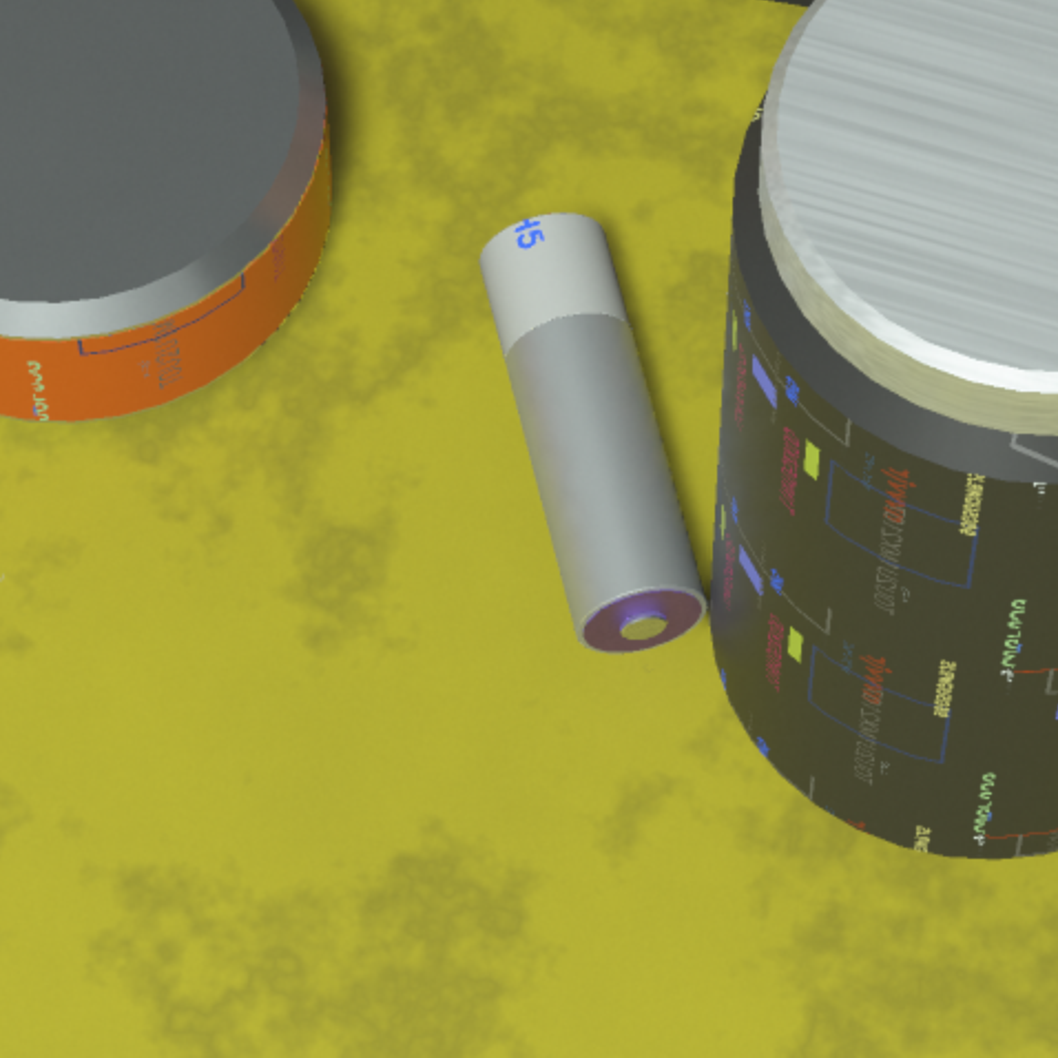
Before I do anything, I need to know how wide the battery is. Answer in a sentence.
Edge to edge, the battery spans 0.8in.
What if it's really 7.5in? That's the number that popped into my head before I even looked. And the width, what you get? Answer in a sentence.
The width of the battery is 0.8in.
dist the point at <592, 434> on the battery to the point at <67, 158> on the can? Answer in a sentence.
The vector from the point at <592, 434> on the battery to the point at <67, 158> on the can has a length of 3.7in.
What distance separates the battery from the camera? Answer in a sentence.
The distance from the camera to the battery is 30.9in.
